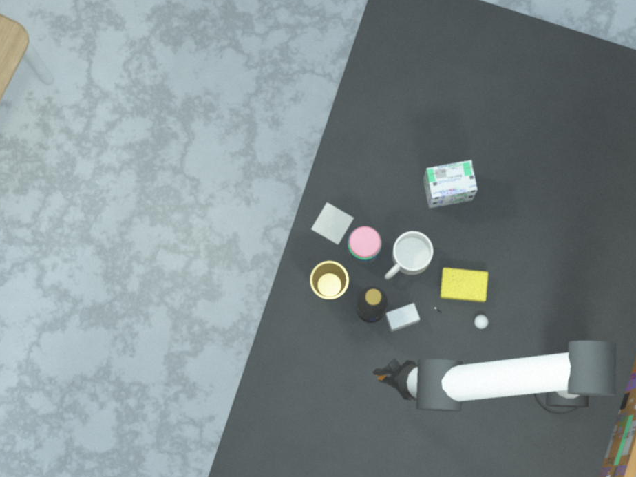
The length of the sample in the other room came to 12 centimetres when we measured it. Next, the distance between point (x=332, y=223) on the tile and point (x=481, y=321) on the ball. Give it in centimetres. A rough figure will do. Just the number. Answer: 36
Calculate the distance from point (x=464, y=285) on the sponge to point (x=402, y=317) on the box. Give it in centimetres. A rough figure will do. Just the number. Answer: 15
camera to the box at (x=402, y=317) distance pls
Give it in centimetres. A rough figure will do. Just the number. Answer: 405
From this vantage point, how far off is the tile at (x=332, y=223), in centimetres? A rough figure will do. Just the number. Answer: 413
